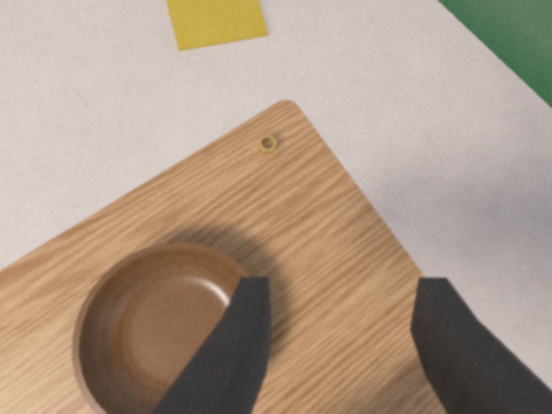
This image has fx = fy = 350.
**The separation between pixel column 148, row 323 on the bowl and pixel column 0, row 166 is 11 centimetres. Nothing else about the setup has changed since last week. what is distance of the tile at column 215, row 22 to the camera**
21 centimetres

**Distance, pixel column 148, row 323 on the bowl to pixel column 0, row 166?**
11 centimetres

